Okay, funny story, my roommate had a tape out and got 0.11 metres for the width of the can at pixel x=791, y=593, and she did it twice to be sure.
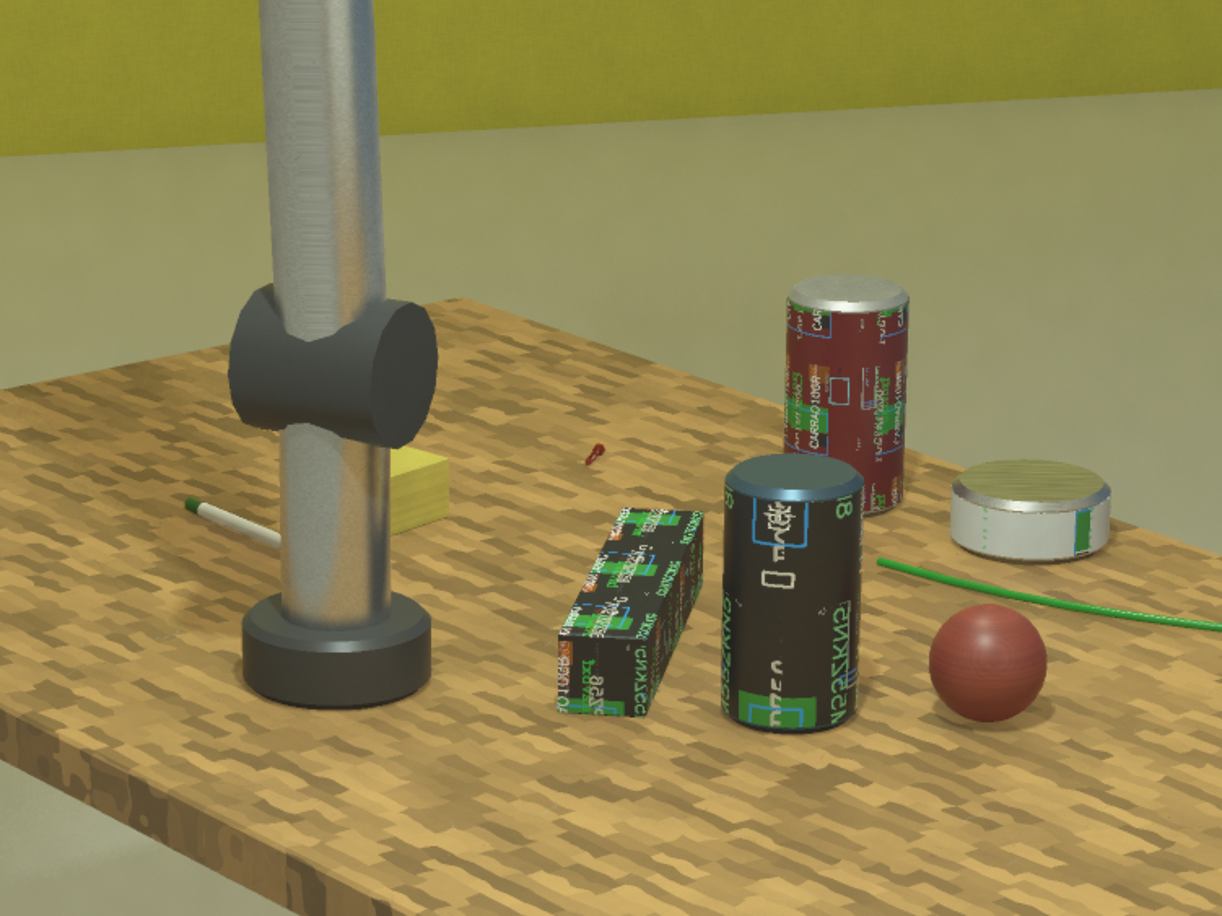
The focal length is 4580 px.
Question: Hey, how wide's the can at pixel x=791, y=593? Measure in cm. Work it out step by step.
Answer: Physical span ≈ 11.0 cm (as stated)
So the width is 11.0 cm.
